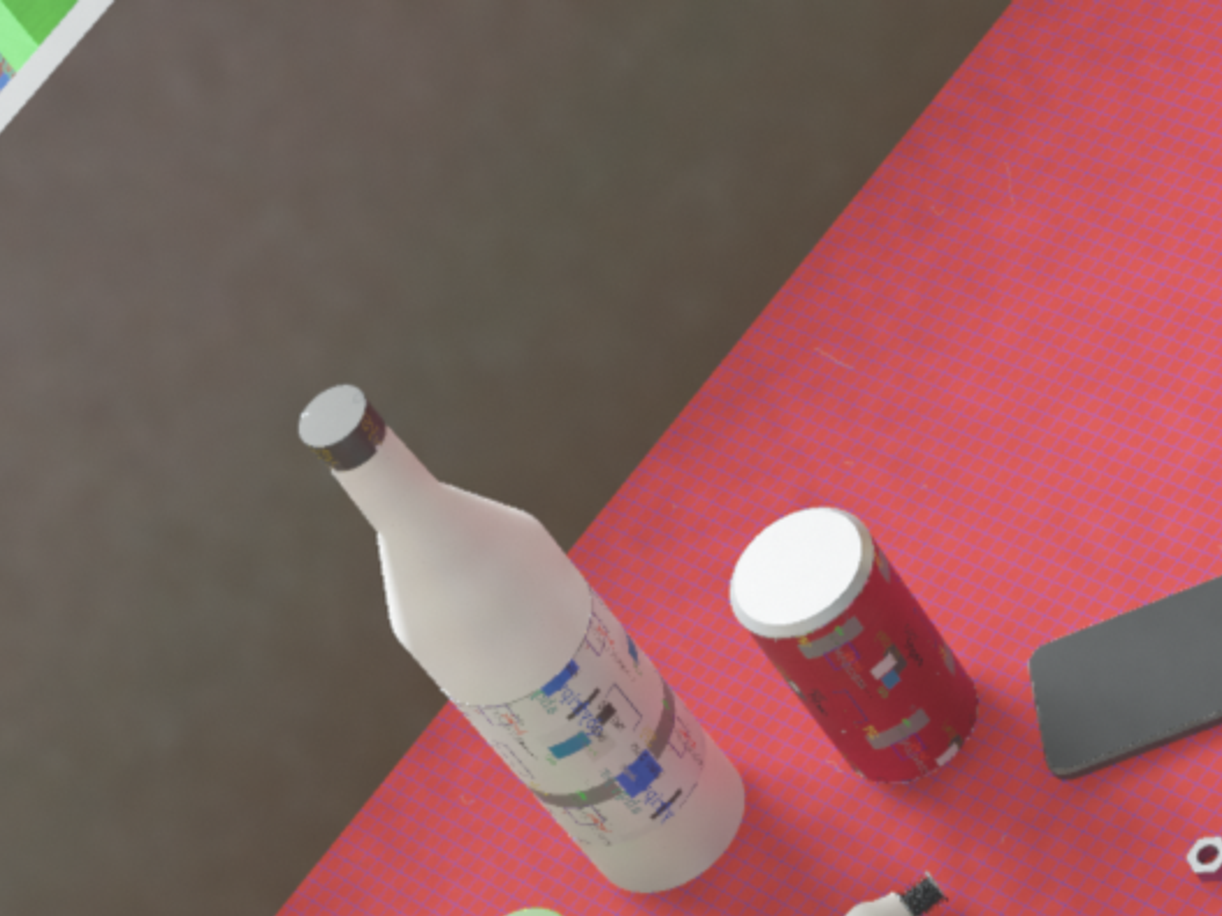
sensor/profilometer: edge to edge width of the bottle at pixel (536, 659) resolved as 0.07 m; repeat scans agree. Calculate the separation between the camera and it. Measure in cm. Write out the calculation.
Actual span: about 7.0 cm (your figure)
Opposite edges: (444, 687), (581, 576)
Span in pixels = sqrt((581 - 444)^2 + (687 - 576)^2) = 176 px
Focal length: about 4210 px
Depth = focal length * actual span / span in pixels = 4210 * 7.0 / 176 = 167.4 cm
